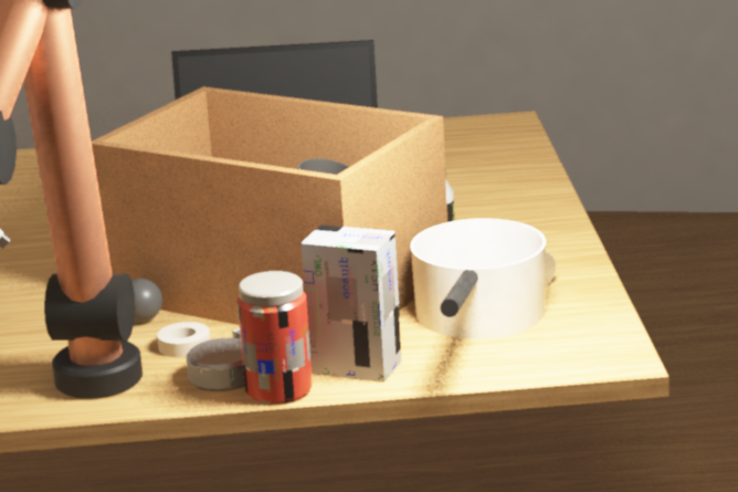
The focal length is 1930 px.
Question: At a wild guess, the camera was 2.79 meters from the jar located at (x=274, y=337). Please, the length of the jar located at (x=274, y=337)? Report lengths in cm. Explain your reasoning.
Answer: Depth ≈ 224.9 cm
Edge pixels: (269, 272), (279, 402)
Size in pixels = √((279 − 269)² + (402 − 272)²) = 130 px
Physical size = depth × size in pixels ÷ focal length = 224.9 × 130 ÷ 1930 = 15.1 cm
